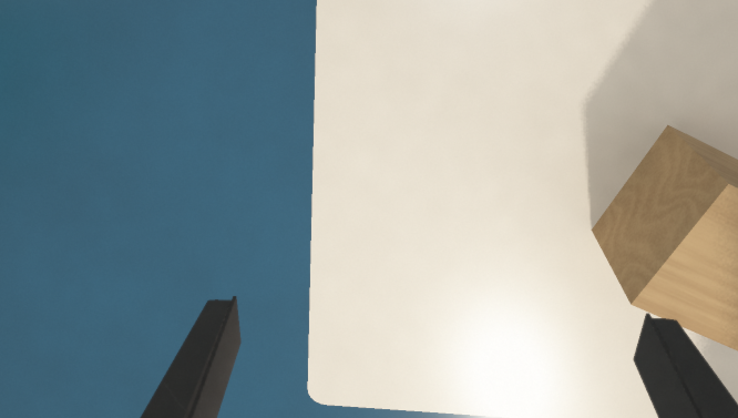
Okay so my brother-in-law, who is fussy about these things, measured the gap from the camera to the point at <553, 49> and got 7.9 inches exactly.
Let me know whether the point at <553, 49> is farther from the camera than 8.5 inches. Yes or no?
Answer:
no
